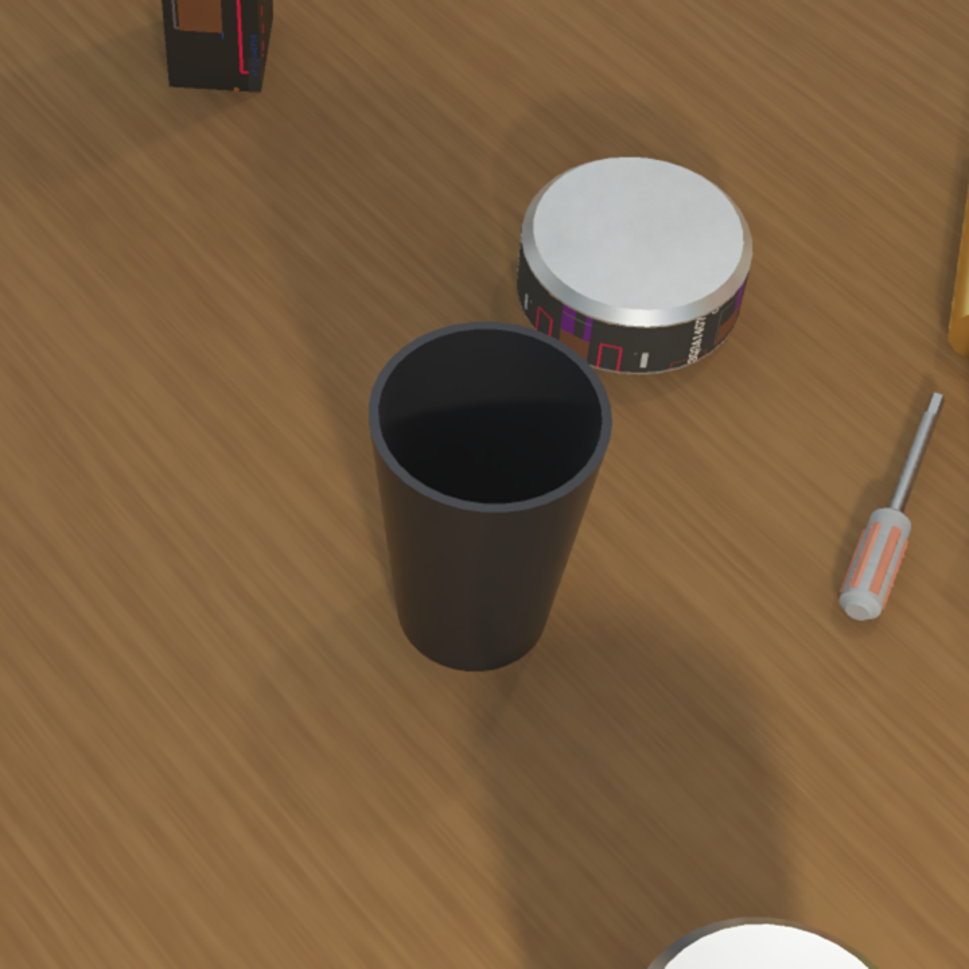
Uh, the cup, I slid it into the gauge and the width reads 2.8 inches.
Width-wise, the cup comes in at 2.8 inches.
